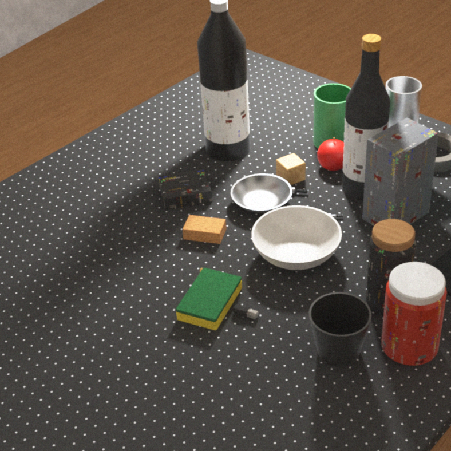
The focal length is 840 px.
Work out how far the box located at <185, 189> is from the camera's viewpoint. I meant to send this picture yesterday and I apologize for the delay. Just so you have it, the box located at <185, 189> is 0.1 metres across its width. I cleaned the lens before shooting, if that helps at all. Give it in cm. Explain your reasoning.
Real size ≈ 10.0 cm, as given
Edge pixels: (161, 193), (209, 185)
Size in pixels = sqrt((209 - 161)^2 + (193 - 185)^2) = 49 px
Depth = focal length * real size / size in pixels = 840 * 10.0 / 49 = 171.4 cm
